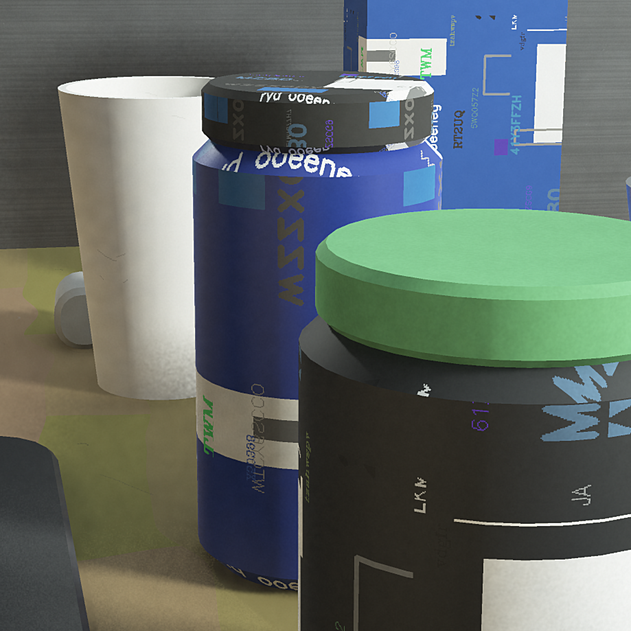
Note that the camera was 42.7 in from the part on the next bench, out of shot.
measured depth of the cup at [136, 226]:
22.4 in
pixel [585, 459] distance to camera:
11 in
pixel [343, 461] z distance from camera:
11.6 in
